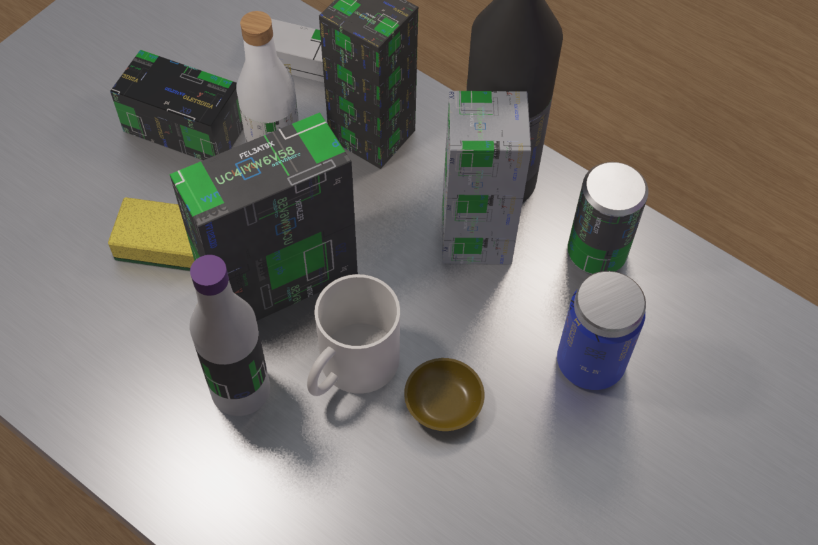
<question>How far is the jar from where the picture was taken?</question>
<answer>1.036 m</answer>
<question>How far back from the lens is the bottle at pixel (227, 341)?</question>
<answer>0.997 m</answer>
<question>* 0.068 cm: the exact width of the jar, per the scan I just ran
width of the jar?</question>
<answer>I think there's been a mix-up: it looks like 0.068 m, not 0.068 cm.</answer>
